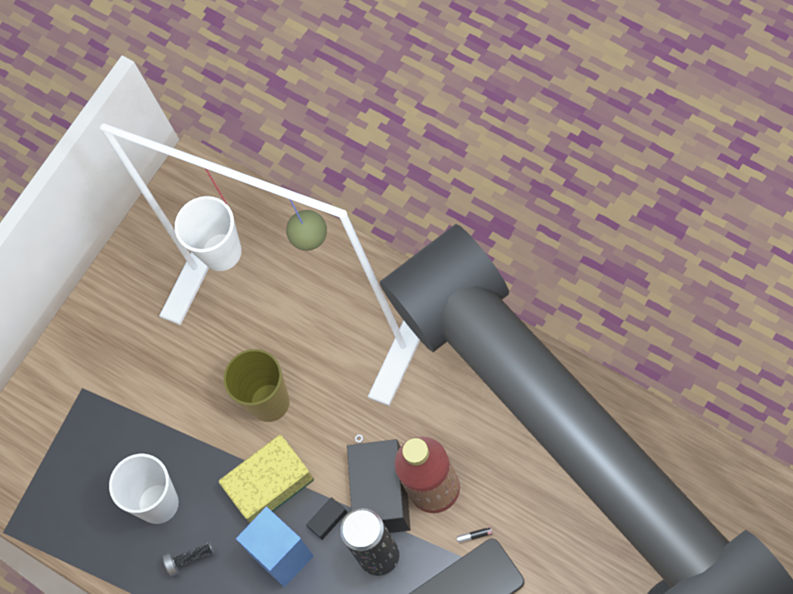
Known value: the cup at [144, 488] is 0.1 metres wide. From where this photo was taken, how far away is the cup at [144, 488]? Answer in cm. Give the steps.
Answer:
Physical size ≈ 10.0 cm (as stated)
Edge pixels: (113, 470), (177, 502)
Apparent size = √((177 − 113)² + (502 − 470)²) = 72 px
Focal length ≈ 2220 px
Distance from the camera = focal length × physical size / apparent size = 2220 × 10.0 / 72 = 308.3 cm
